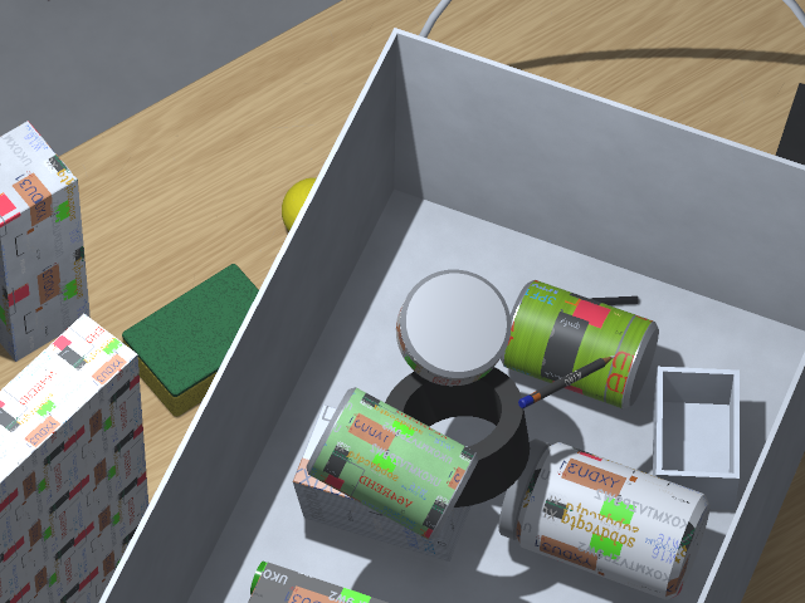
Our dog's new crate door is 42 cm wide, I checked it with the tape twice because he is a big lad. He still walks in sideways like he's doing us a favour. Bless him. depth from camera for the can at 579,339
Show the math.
Actual span ≈ 6.3 cm
Edge pixels: (568, 373), (594, 300)
Span in pixels = sqrt((594 - 568)^2 + (373 - 300)^2) = 77 px
Focal length ≈ 4200 px
Distance = focal length * actual span / span in pixels = 4200 * 6.3 / 77 = 343.6 cm
